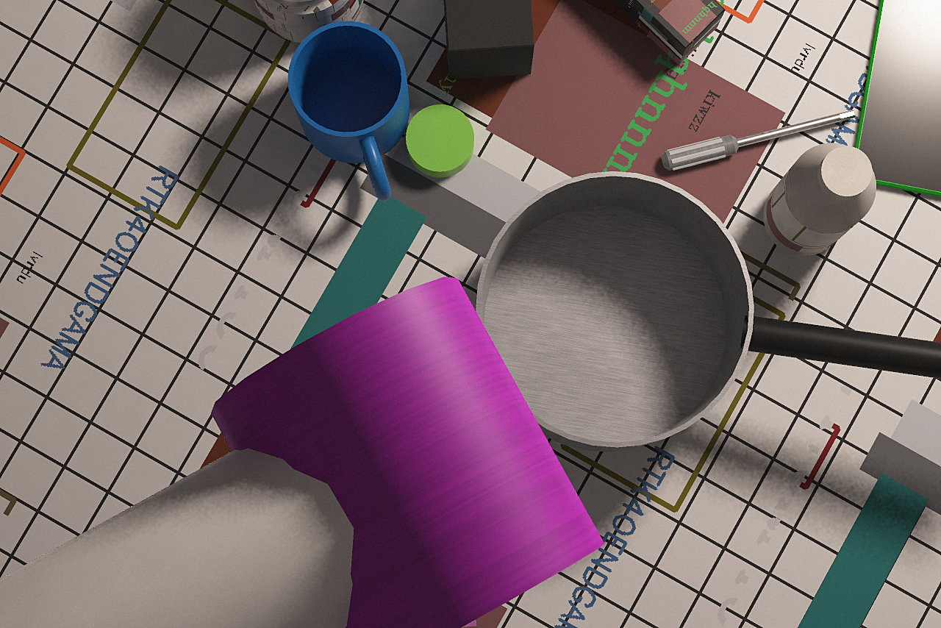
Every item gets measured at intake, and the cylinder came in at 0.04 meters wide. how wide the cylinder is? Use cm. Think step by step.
Physical size ≈ 4.0 cm (your figure)
So the width is 4.0 cm.
